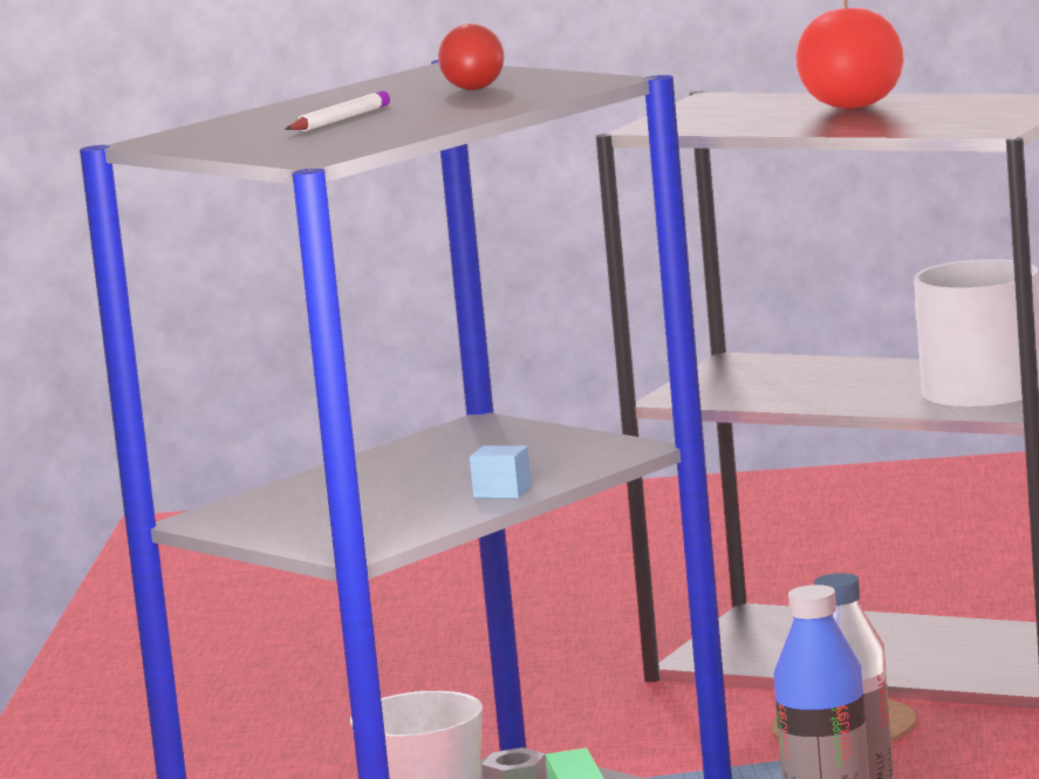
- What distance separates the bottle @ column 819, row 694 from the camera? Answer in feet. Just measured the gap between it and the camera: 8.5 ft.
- 8.5 ft
